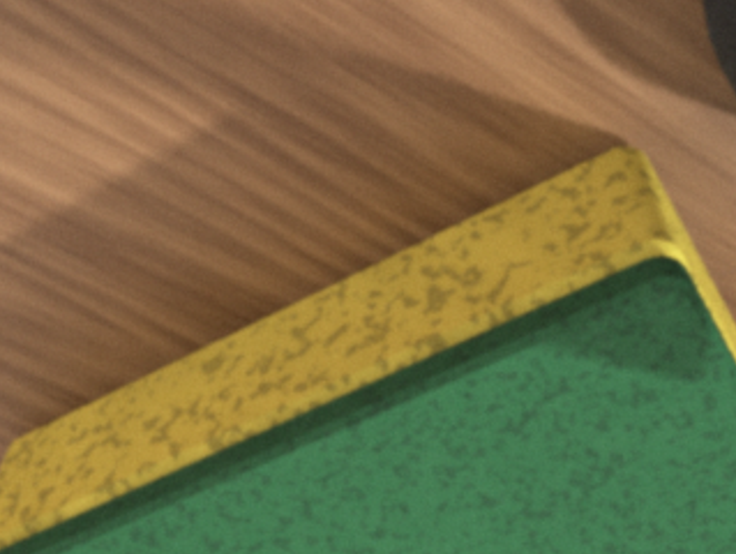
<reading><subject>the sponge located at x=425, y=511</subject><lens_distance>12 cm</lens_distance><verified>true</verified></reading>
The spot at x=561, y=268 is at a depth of 11 cm.
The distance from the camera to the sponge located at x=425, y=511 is 12 cm.
